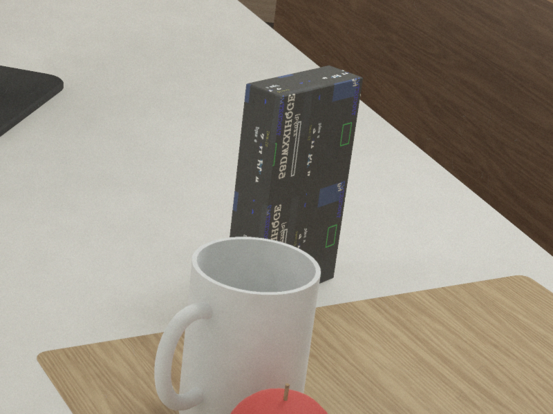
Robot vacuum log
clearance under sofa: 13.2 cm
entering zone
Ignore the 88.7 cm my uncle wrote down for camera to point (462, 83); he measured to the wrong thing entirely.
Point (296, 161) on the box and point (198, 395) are 21.7 cm apart.
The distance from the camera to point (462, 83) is 167.7 cm.
